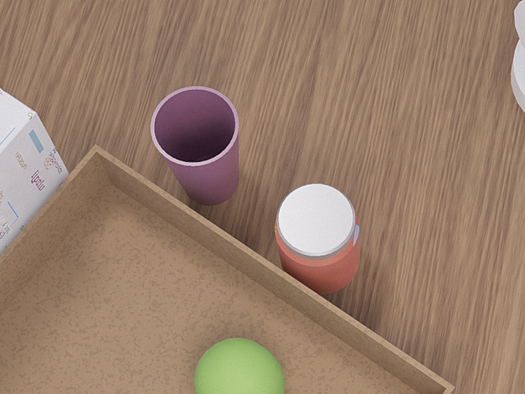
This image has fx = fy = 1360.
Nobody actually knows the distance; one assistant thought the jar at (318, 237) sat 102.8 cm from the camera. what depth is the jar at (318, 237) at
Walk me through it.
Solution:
Actual span ≈ 6.9 cm
Endpoints: (276, 240), (358, 237)
Span in the image = √((358 - 276)² + (240 - 237)²) = 82 px
Depth = focal length · actual span / span in the image = 1360 · 6.9 / 82 = 114.4 cm
